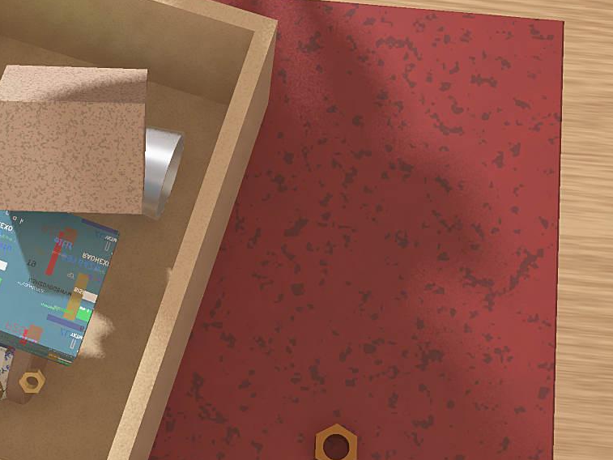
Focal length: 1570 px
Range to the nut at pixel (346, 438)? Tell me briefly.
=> About 122.3 cm.
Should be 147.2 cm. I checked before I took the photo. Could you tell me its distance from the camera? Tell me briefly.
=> Using the given value, 147.2 cm.
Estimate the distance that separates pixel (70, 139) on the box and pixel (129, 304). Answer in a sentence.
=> It comes to 28.1 cm.
